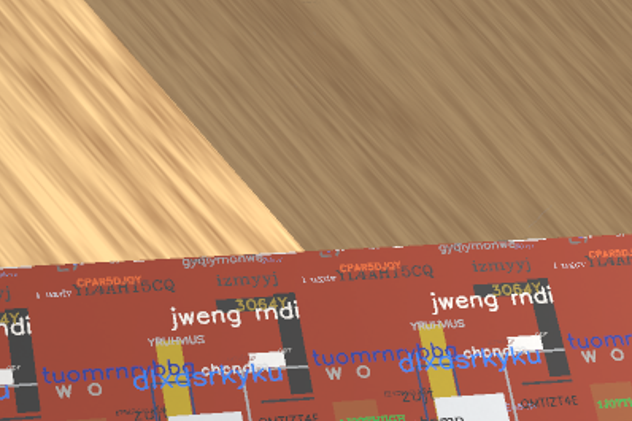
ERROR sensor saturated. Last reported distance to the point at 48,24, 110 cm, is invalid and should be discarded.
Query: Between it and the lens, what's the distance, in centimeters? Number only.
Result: 86.3
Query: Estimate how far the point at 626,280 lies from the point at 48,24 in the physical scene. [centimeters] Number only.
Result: 40.1
